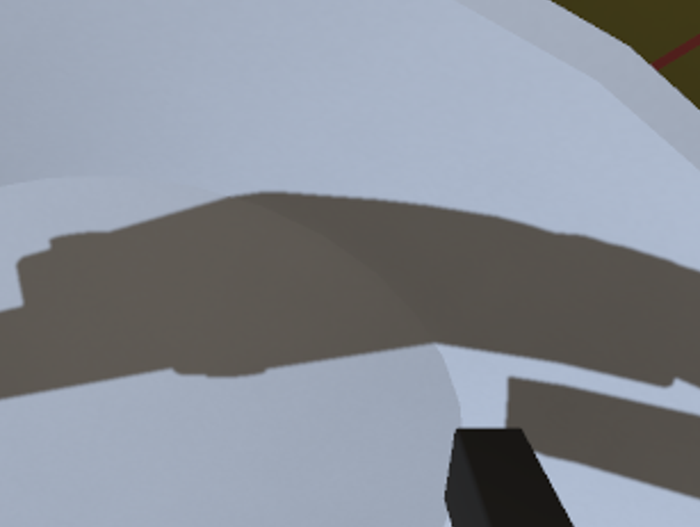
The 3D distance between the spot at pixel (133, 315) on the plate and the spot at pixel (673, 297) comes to 0.053 m.
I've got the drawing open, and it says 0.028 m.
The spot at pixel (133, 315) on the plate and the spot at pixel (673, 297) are 0.028 m apart.
